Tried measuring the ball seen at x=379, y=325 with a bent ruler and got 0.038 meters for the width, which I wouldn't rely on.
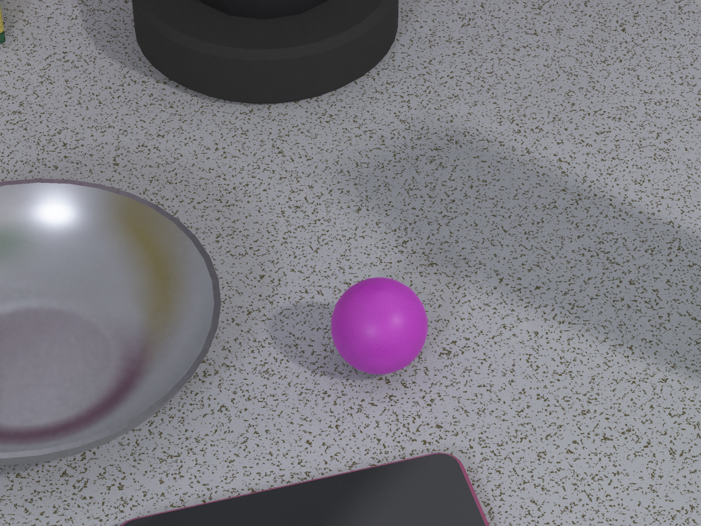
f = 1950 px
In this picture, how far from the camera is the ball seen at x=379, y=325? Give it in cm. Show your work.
True size ≈ 4.2 cm
Edges: (331, 326), (427, 326)
Size in the image = 427 − 331 = 96 px
Depth = focal length × true size ÷ size in the image = 1950 × 4.2 ÷ 96 = 85.3 cm
